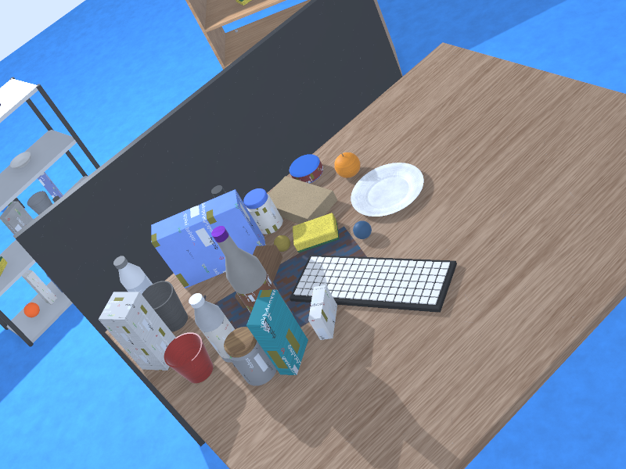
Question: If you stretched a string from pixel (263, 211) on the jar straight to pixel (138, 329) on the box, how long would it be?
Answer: 1.4 feet

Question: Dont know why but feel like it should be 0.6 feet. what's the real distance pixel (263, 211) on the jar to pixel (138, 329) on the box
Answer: 1.4 feet

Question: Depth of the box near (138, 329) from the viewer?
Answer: 5.8 feet

